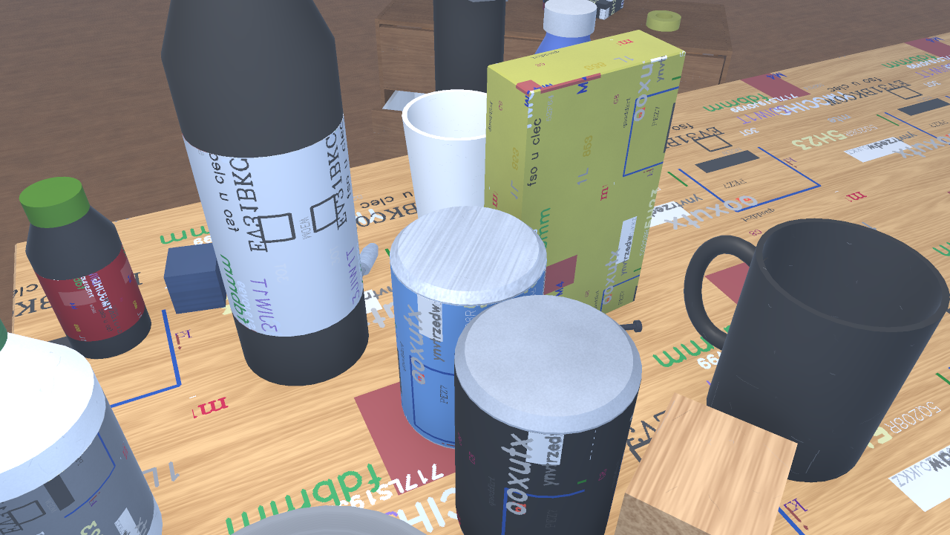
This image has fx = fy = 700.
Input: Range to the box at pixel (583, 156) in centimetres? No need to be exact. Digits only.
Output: 36
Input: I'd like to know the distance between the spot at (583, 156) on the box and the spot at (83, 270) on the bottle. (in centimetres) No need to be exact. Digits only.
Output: 28
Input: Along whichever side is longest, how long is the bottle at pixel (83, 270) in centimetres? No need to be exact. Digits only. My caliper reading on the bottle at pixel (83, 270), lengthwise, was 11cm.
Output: 11
